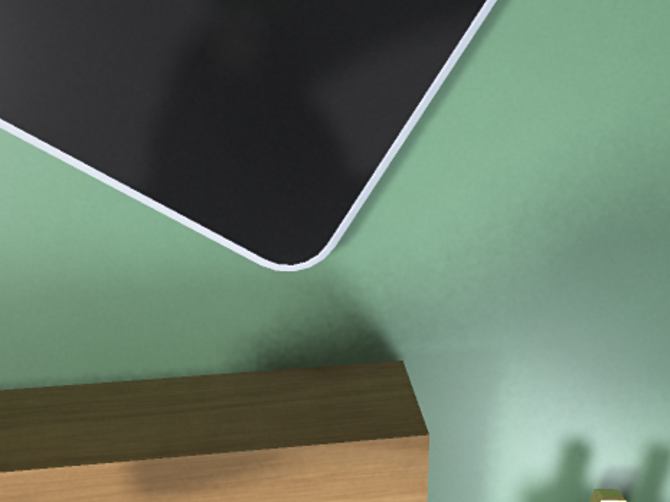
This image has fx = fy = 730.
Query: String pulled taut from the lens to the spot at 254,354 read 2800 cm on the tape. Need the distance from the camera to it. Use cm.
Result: About 15.6 cm, going by the photo. Is 2800 cm a typo?
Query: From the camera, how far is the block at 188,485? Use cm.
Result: 13.3 cm from the camera.
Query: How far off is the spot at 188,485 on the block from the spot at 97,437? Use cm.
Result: They're about 1.9 cm apart.
